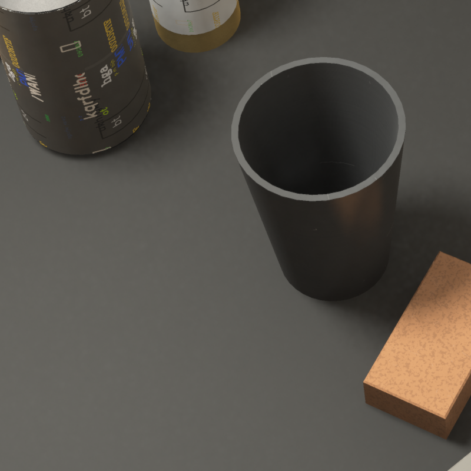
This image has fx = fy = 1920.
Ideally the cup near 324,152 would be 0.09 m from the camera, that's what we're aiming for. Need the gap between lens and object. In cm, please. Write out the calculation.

Real size: about 6.9 cm
Edge pixels: (241, 167), (397, 187)
Apparent size = sqrt((397 - 241)^2 + (187 - 167)^2) = 157 px
Distance = focal length * real size / apparent size = 1920 * 6.9 / 157 = 84.4 cm
